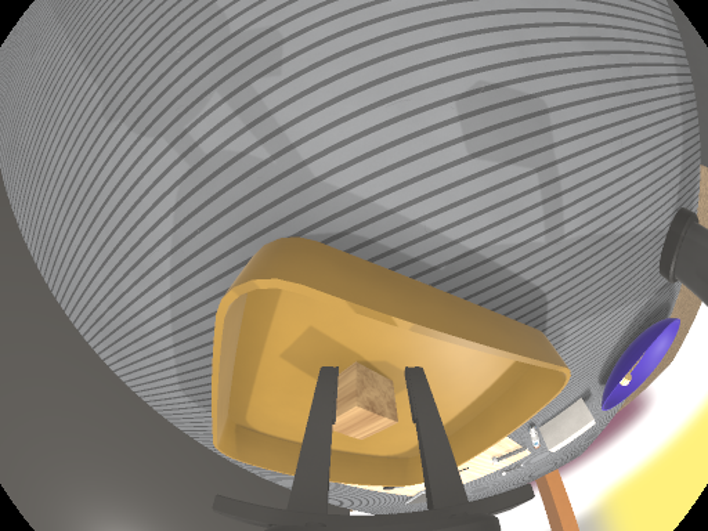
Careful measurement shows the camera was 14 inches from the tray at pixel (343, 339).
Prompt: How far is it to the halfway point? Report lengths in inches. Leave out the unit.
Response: 7

